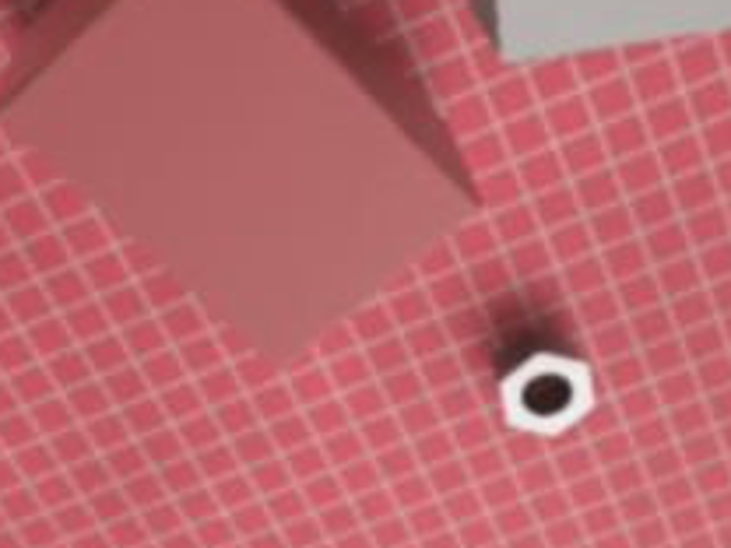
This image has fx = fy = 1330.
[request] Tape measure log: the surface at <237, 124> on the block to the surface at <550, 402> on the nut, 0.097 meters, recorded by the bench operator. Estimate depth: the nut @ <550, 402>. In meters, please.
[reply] 0.258
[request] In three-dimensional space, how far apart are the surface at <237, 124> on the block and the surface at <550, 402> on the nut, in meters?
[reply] 0.097
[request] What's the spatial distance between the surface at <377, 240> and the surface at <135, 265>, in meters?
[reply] 0.056
